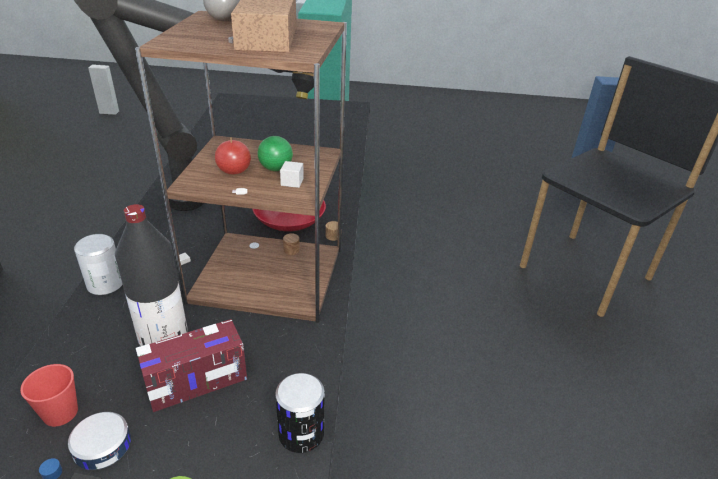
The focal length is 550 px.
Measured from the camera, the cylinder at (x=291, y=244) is 125.3 centimeters away.
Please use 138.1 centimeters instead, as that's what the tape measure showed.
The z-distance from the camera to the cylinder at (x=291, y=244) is 138.1 centimeters.
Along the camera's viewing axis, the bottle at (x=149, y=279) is 98.2 centimeters out.
